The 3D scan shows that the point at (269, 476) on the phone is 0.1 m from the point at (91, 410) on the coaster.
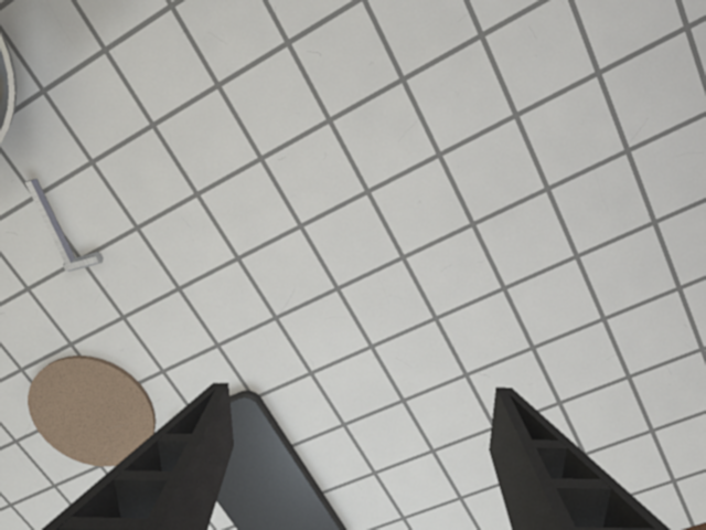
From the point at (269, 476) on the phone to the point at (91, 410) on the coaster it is 0.1 m.
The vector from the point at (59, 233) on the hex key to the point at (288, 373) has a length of 0.126 m.
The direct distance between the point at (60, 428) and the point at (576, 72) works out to 0.304 m.
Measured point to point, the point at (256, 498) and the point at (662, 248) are 0.236 m apart.
